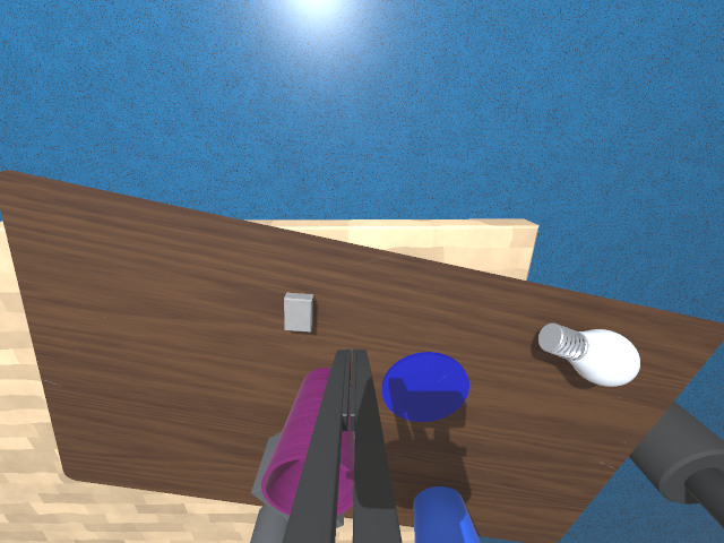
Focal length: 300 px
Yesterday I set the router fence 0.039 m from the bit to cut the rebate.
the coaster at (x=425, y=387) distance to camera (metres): 0.298
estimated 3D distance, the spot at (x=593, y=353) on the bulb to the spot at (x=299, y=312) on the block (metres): 0.245
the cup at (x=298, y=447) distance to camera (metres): 0.206
